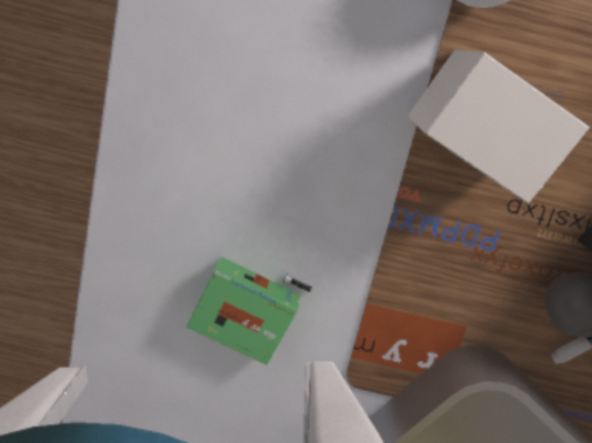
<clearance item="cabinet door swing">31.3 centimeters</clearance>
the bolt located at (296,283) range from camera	39.1 centimeters.
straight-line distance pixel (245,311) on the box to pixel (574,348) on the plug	23.7 centimeters.
